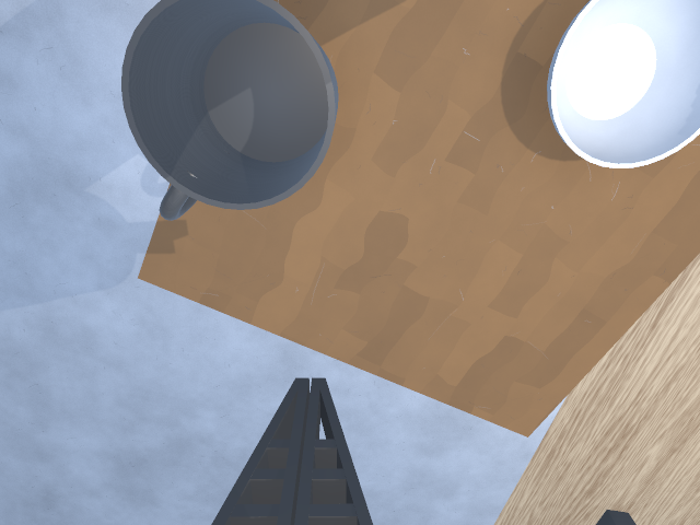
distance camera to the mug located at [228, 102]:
275 mm
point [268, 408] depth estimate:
393 mm
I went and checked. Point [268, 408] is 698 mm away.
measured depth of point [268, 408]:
698 mm
